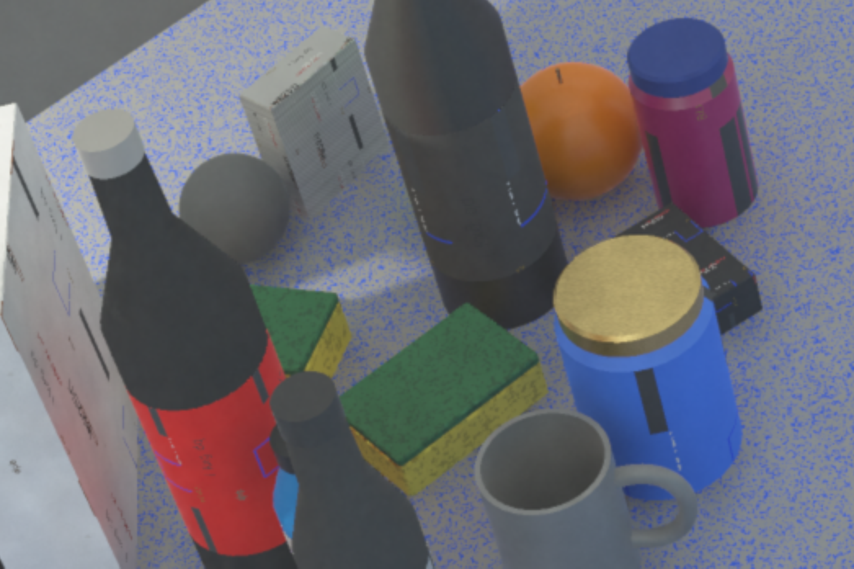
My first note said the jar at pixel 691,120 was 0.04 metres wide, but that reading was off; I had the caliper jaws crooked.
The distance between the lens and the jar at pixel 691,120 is 1.45 metres.
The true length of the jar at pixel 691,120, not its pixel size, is 0.12 metres.
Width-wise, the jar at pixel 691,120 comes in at 0.06 metres.
